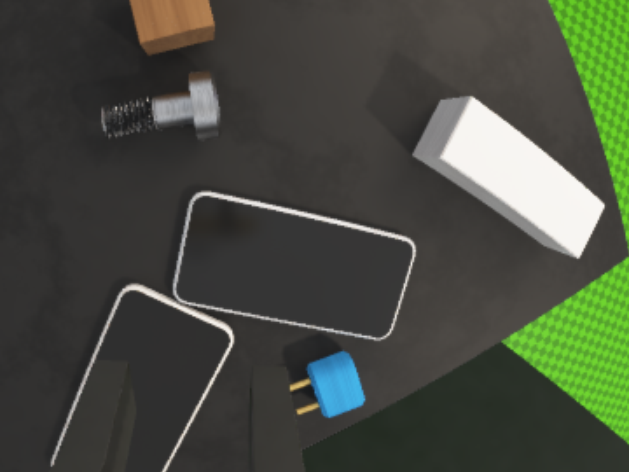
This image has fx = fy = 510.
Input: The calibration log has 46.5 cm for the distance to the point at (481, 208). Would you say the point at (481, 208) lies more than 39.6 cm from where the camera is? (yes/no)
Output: yes
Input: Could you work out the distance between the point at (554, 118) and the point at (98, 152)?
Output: roughly 42 cm
